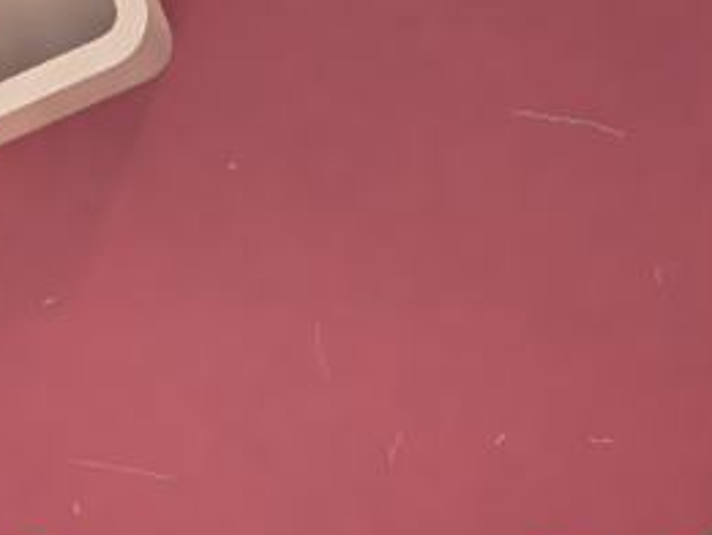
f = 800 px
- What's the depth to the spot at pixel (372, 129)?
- 28.3cm.
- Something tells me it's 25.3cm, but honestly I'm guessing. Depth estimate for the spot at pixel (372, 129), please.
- 28.3cm.
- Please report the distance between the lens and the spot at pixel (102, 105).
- 26.7cm.
